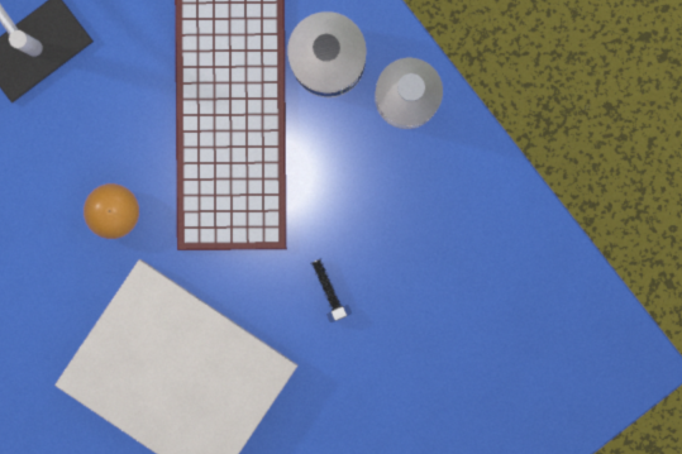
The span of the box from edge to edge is 0.7 feet.
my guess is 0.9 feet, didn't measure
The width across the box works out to 0.7 feet.
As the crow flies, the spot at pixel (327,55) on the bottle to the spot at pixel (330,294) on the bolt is 1.3 feet.
